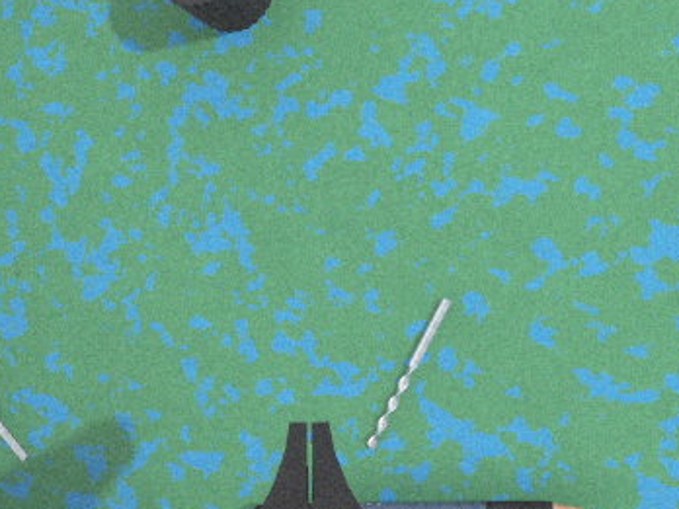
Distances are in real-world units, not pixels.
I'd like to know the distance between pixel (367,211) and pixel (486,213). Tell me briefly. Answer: Roughly 38 millimetres.
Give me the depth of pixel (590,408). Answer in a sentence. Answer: That's 212 millimetres.
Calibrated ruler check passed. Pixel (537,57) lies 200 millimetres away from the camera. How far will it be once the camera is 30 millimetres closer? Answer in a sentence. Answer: That comes to 170 millimetres.
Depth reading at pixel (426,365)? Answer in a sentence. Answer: That's 211 millimetres.
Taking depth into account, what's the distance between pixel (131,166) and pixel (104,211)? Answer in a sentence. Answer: It comes to 19 millimetres.
